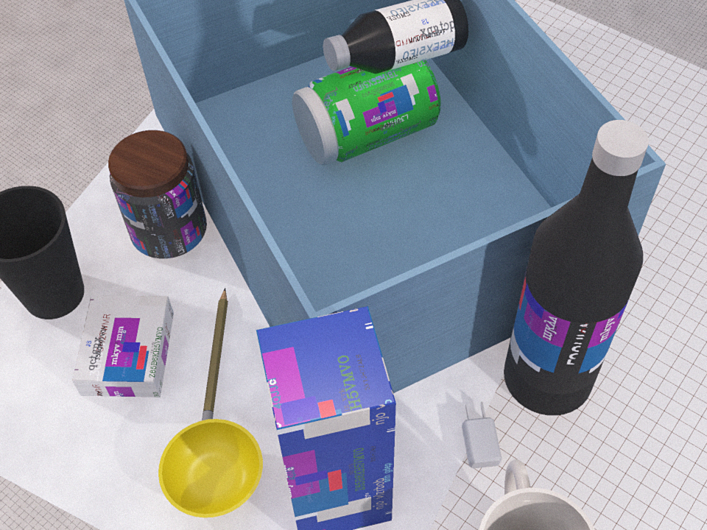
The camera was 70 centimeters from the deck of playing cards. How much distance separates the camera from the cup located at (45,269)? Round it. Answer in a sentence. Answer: The distance from the camera to the cup located at (45,269) is 79 centimeters.
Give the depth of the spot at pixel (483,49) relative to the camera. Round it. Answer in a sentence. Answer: The distance from the camera to the spot at pixel (483,49) is 91 centimeters.
